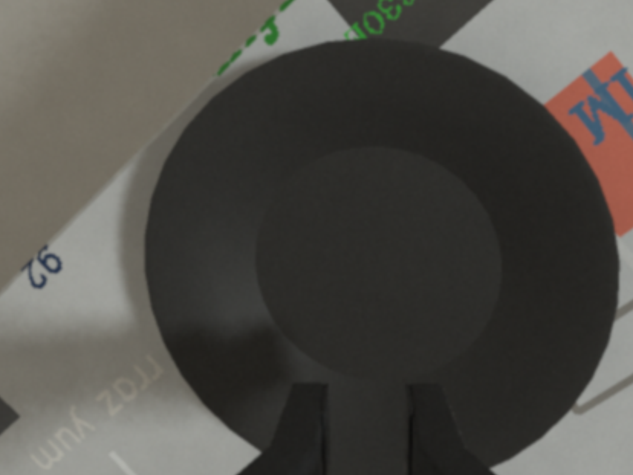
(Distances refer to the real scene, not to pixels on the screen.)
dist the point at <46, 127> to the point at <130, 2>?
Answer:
Roughly 26cm.
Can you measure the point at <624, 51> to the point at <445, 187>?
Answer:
Around 6.9cm, point to point.
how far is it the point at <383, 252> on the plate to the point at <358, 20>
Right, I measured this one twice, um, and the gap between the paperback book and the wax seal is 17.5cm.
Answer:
I get 7.8cm.
